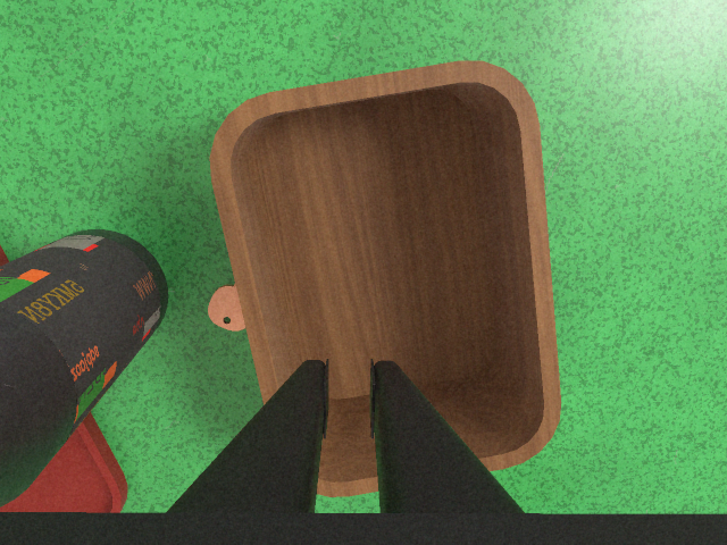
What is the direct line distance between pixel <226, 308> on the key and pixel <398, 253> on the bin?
roughly 9.4 cm
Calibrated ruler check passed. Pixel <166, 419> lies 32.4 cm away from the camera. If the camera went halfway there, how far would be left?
16.2 cm
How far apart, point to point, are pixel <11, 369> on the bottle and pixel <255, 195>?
roughly 12.3 cm
